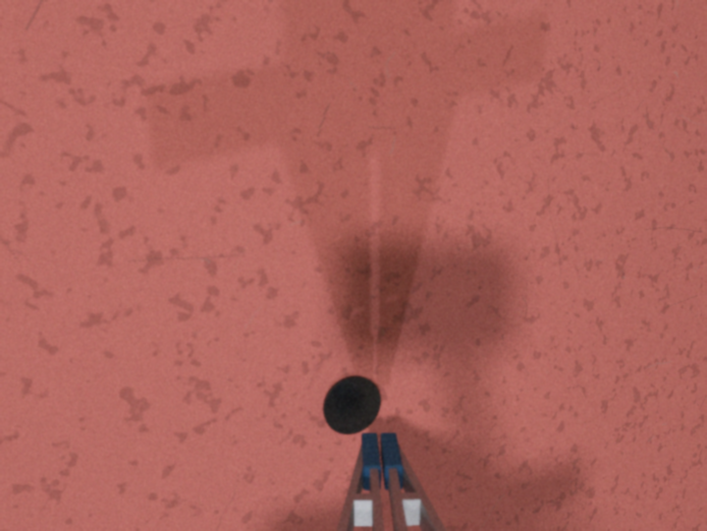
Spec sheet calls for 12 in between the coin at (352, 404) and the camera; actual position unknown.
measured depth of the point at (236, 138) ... 5 in
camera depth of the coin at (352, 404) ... 6 in
